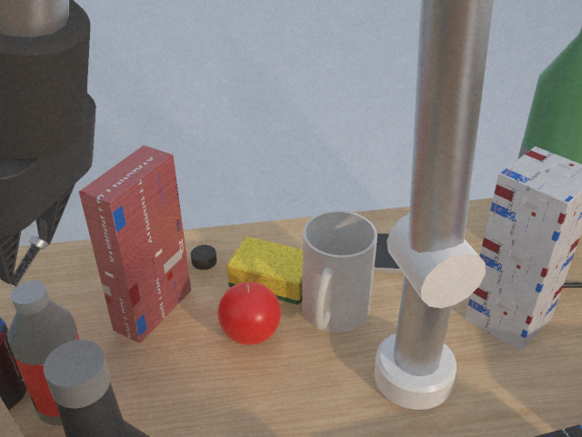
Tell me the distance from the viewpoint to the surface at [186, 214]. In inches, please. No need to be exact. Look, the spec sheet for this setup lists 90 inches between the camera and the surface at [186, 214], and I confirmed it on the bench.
90 inches
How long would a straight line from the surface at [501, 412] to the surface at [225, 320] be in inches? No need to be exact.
14 inches
